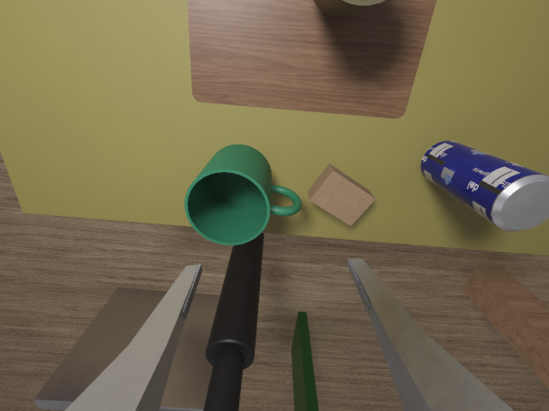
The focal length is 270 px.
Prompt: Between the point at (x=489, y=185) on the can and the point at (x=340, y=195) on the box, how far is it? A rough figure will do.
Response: ~6 inches

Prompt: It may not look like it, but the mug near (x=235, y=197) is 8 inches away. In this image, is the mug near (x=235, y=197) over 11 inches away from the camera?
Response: No

